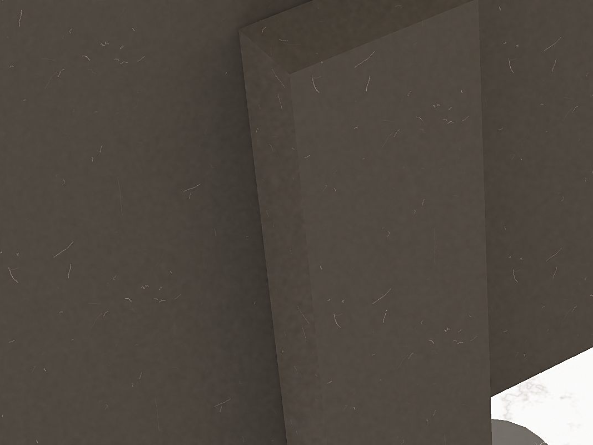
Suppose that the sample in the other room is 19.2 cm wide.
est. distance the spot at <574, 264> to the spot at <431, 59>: 13.6 cm
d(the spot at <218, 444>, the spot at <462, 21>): 14.9 cm
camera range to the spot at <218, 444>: 58.5 cm
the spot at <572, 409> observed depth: 79.4 cm
